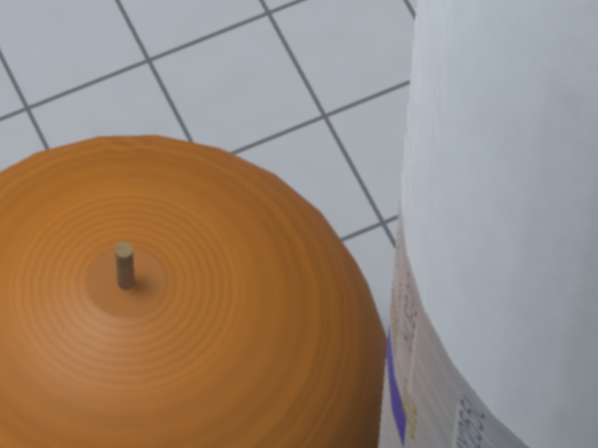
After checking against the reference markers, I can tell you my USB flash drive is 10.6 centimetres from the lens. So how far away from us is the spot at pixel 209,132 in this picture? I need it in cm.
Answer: 57.9
